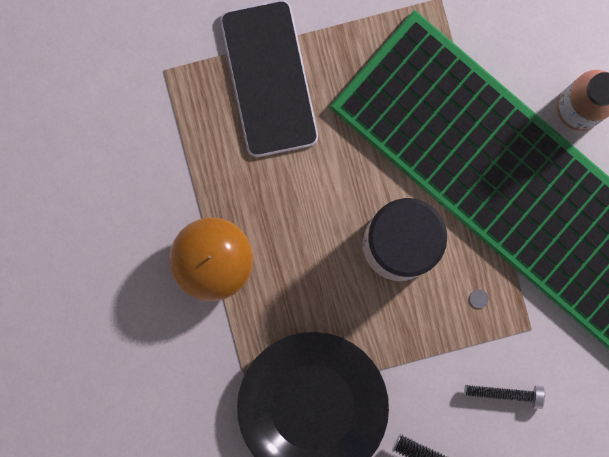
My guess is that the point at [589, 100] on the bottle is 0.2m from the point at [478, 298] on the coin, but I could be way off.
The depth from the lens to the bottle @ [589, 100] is 1.64m.
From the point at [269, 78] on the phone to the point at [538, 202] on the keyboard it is 0.29m.
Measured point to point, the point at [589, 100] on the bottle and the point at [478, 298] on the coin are 0.23m apart.
